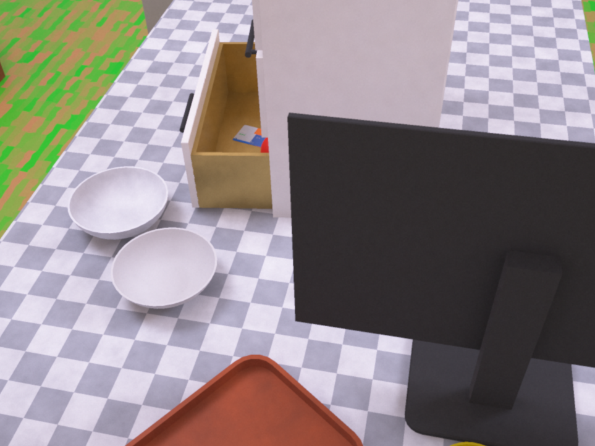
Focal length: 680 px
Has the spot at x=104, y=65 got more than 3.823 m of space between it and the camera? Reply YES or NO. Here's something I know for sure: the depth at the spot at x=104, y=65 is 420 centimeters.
YES

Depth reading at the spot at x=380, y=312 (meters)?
Approximately 1.094 m

